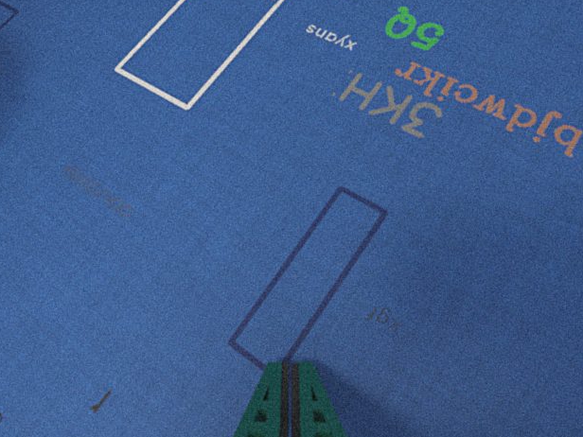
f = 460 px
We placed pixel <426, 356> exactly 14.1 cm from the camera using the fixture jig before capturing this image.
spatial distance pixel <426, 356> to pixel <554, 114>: 9.9 cm
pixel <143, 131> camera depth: 19.2 cm
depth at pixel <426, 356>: 14.1 cm
